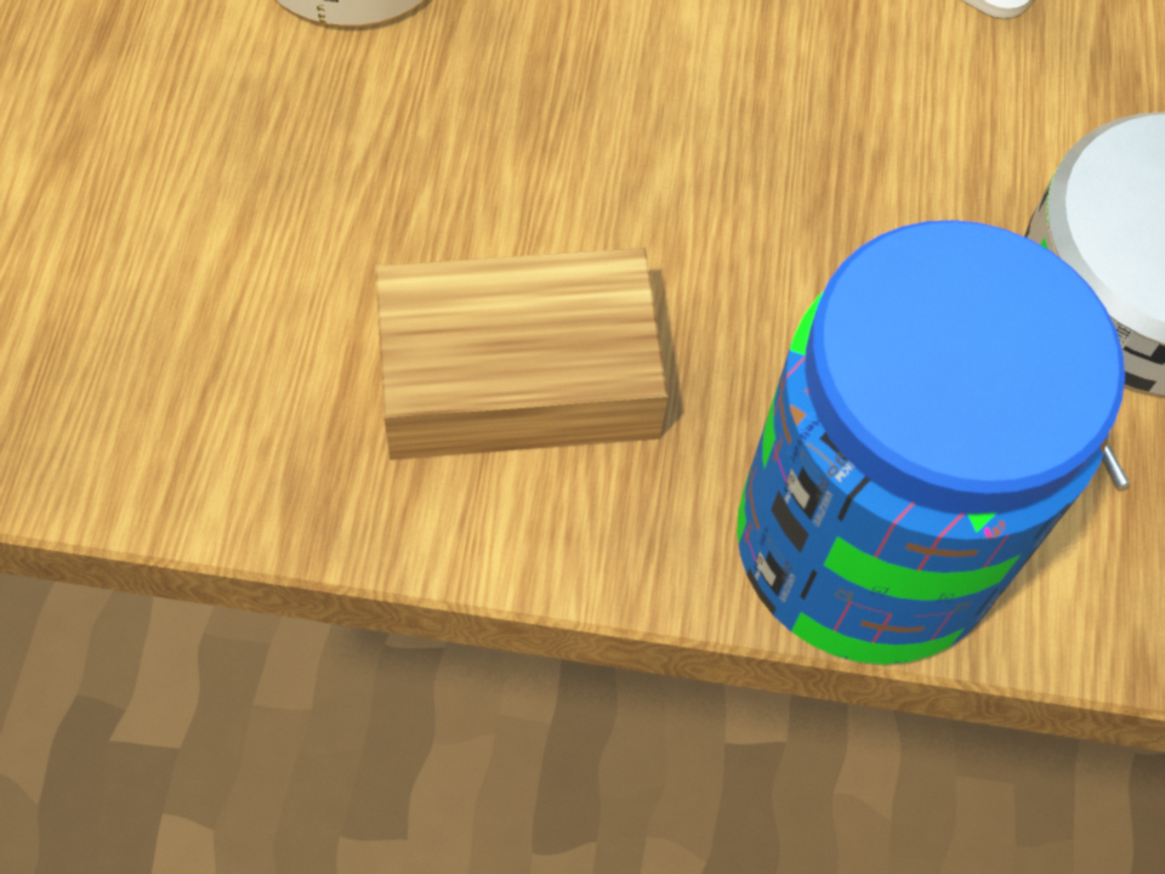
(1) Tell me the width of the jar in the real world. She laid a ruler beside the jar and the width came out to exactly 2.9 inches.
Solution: 2.9 inches.
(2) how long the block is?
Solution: 3.1 inches.
